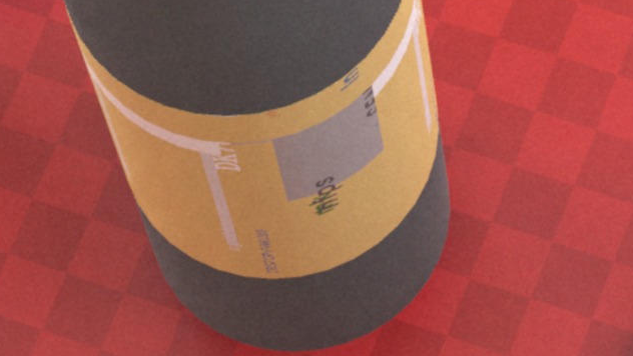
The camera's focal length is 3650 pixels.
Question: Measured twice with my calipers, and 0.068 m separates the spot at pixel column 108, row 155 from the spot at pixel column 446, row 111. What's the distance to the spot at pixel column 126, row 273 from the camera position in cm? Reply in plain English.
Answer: 71.9 cm.

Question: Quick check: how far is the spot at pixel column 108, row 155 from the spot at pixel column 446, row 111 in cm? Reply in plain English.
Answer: The answer is 6.8 cm.

